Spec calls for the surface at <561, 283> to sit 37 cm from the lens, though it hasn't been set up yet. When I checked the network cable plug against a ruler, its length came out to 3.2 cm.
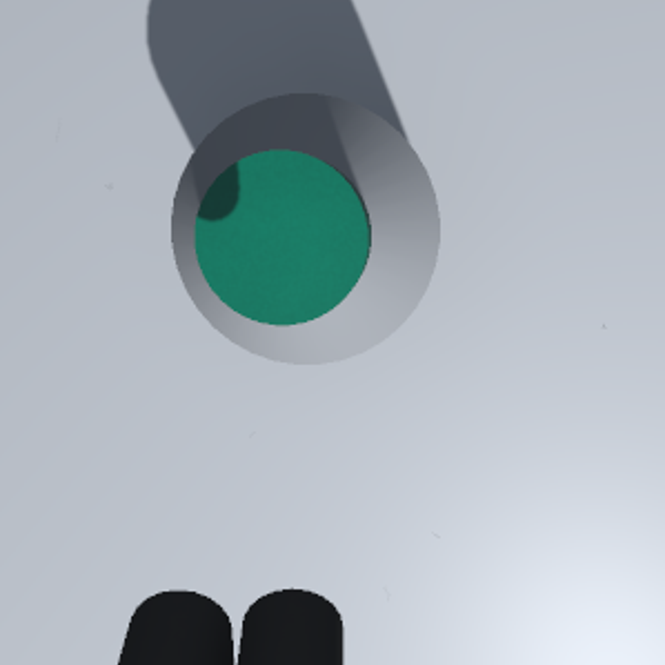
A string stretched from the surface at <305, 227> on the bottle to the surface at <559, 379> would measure 13.9 cm.
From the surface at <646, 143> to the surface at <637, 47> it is 2.7 cm.
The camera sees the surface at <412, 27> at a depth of 26.4 cm.
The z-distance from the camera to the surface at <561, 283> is 27.1 cm.
